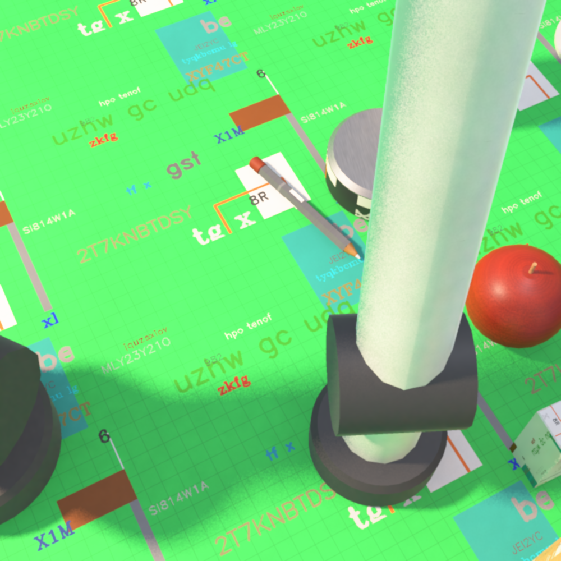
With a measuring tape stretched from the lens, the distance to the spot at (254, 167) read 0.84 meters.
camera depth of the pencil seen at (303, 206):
0.816 meters
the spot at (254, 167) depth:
0.84 meters
